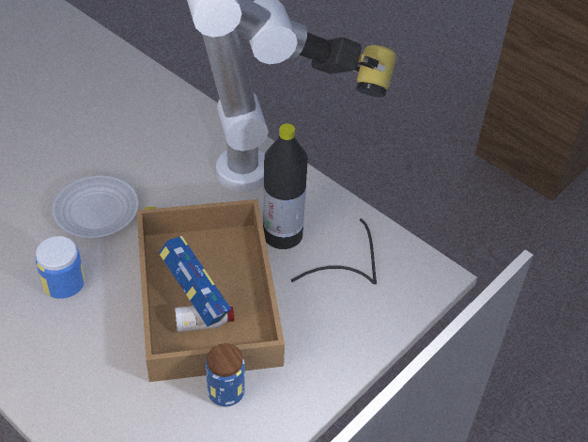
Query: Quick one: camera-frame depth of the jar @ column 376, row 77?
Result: ~2m.
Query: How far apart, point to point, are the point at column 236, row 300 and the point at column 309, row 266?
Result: ~0.2m.
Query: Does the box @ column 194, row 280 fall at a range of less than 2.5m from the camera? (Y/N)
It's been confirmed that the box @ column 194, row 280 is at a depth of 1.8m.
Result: Y.
